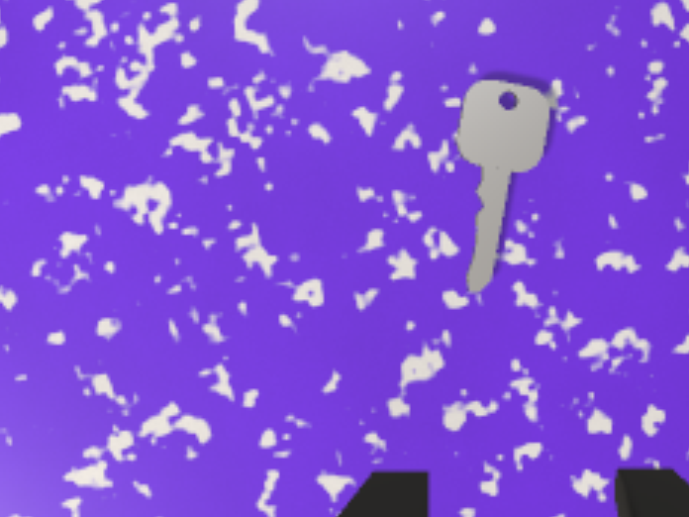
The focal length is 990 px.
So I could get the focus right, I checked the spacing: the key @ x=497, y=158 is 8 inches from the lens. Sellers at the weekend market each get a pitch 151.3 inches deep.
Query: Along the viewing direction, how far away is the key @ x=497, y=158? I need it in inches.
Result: 8
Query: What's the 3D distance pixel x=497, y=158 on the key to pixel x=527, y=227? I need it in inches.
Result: 0.6
